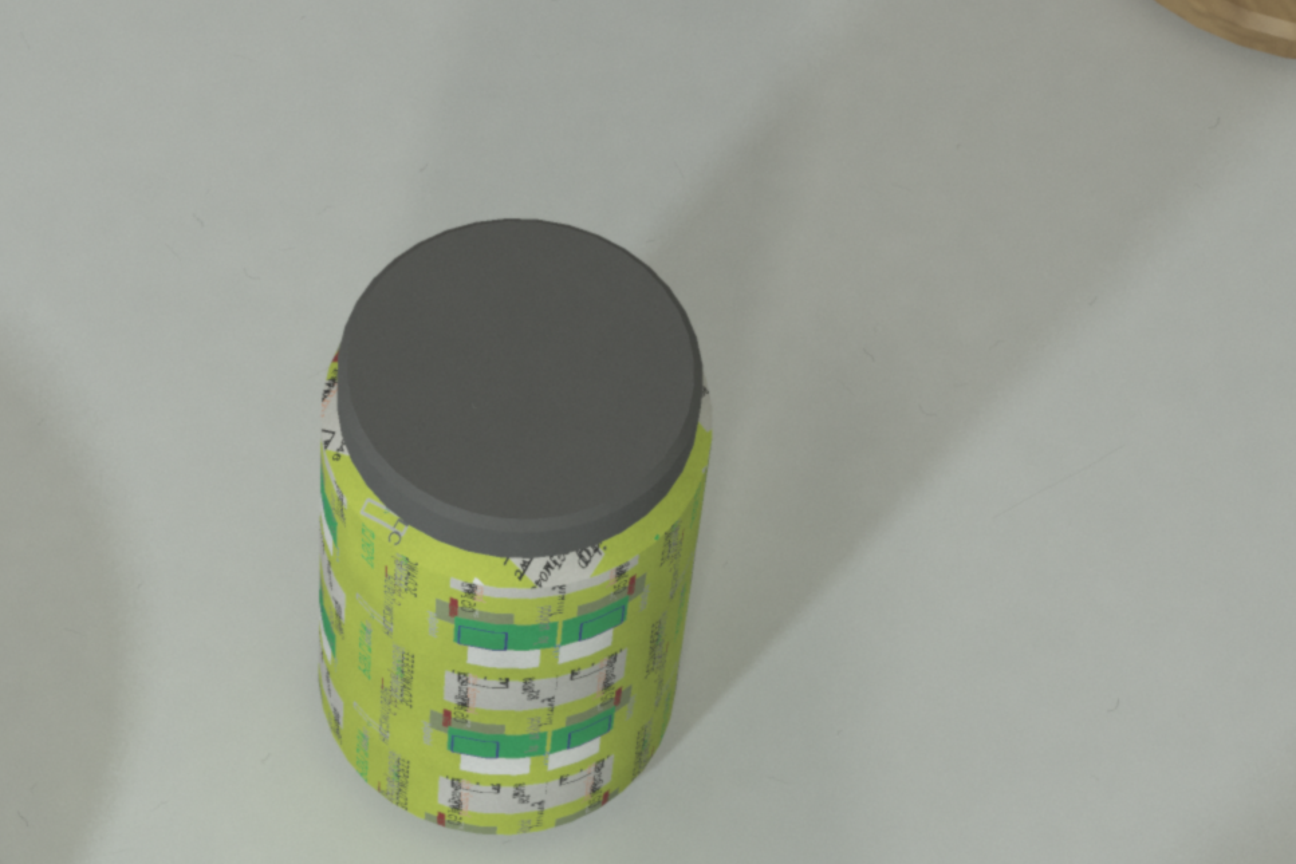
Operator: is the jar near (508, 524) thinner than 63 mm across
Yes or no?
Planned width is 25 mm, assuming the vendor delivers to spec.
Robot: No
